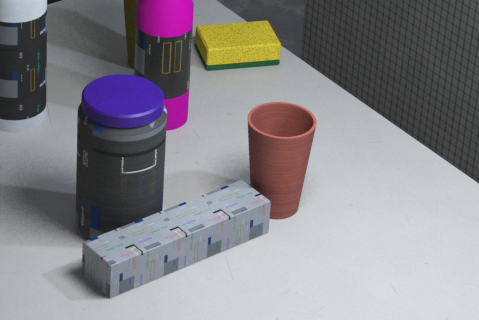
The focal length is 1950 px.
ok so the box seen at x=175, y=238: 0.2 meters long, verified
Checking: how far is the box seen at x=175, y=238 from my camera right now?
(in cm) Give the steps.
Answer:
Real span ≈ 20.0 cm, as given
Edges: (83, 275), (269, 200)
Span in the image = √((269 − 83)² + (275 − 200)²) = 201 px
Depth = focal length × real span / span in the image = 1950 × 20.0 / 201 = 194.0 cm
